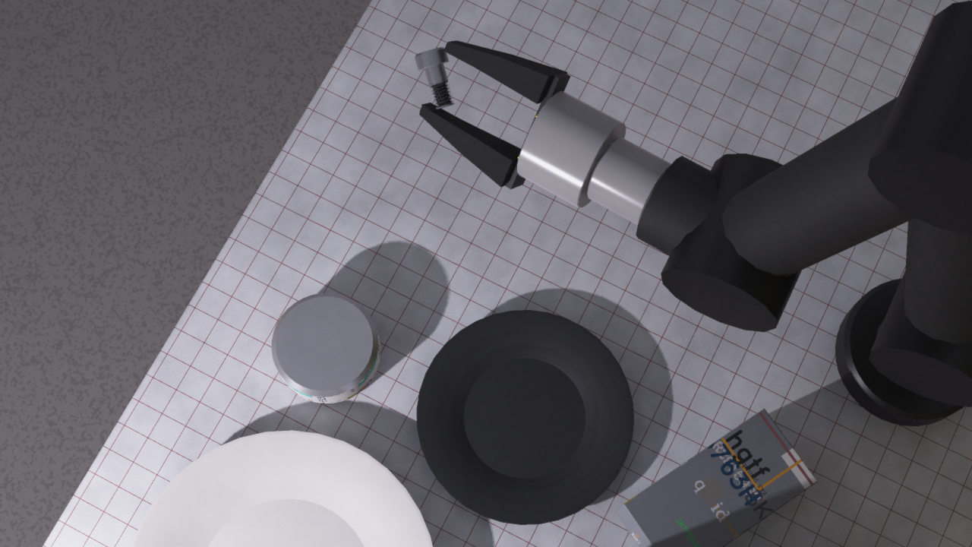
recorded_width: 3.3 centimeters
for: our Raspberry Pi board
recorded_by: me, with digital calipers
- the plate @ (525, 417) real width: 17.2 centimeters
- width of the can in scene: 8.5 centimeters
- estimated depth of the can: 107.8 centimeters
